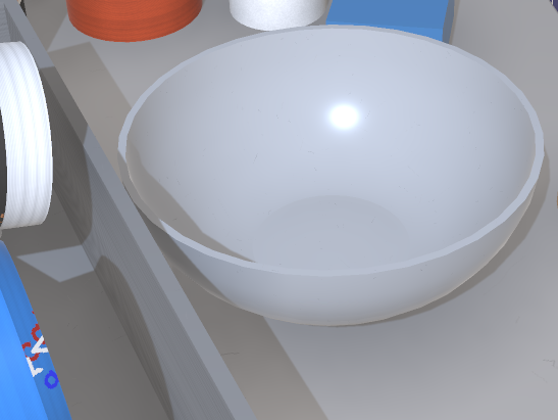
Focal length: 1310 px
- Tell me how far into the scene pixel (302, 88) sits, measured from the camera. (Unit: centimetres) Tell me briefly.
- Pixel (302, 88) sits 55.6 cm from the camera.
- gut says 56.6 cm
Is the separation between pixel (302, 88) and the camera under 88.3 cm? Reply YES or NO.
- YES
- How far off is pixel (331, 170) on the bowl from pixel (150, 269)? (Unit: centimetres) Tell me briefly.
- Pixel (331, 170) on the bowl and pixel (150, 269) are 16.2 cm apart.
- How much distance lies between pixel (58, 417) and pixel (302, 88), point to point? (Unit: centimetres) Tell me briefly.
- The distance from pixel (58, 417) to pixel (302, 88) is 25.2 cm.
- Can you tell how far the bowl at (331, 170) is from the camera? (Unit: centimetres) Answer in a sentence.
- In camera coordinates, the bowl at (331, 170) has a depth of 55.3 cm.
